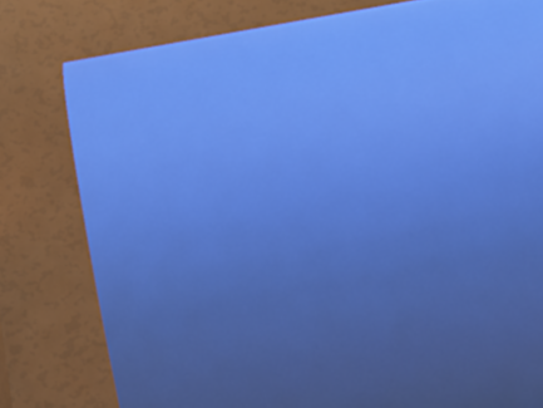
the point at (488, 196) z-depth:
37.5 centimeters
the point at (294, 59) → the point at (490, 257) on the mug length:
4 centimeters
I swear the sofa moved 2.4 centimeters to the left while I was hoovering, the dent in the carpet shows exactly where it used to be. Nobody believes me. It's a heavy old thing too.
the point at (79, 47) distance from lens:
63.4 centimeters
